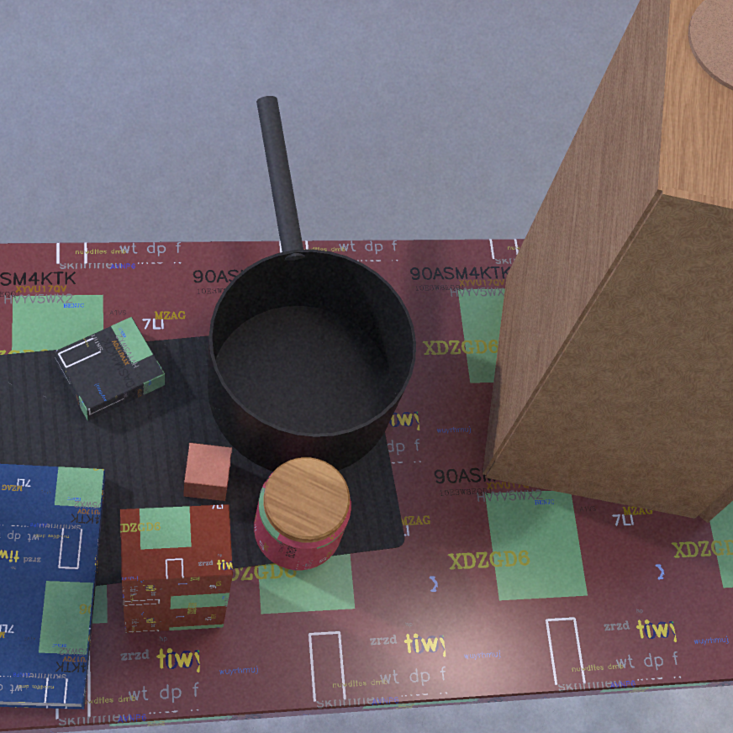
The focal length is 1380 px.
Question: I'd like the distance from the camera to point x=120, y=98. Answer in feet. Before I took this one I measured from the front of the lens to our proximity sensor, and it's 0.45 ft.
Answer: 5.5

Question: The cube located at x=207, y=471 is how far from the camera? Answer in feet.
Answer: 4.4

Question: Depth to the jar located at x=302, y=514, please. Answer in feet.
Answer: 4.2

